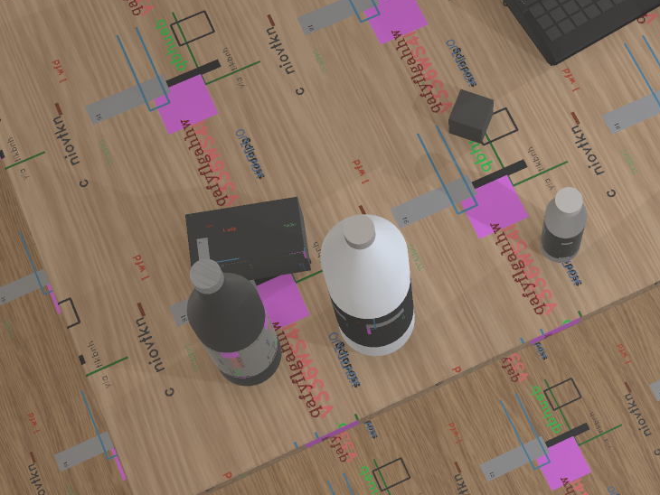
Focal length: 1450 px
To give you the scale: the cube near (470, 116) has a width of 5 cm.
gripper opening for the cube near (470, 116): 5 cm
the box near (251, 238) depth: 177 cm
